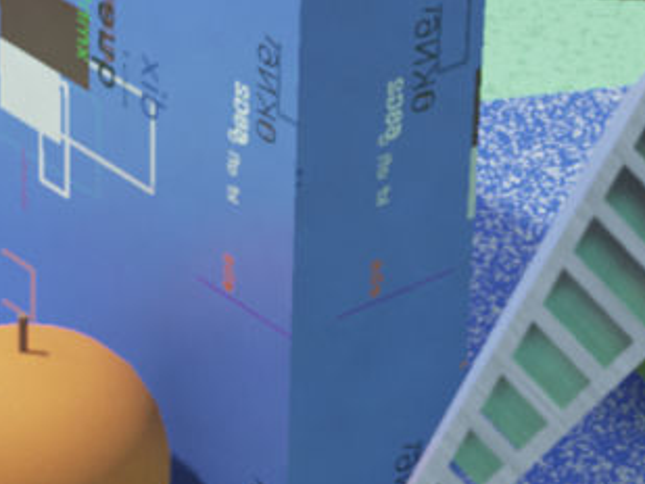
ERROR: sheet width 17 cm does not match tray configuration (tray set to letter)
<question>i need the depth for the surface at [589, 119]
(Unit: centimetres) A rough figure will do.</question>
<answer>122 cm</answer>
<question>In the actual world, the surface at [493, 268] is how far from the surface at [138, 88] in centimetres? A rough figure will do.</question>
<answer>20 cm</answer>
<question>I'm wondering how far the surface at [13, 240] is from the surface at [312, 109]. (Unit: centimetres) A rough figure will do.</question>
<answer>14 cm</answer>
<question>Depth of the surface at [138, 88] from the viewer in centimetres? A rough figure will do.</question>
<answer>96 cm</answer>
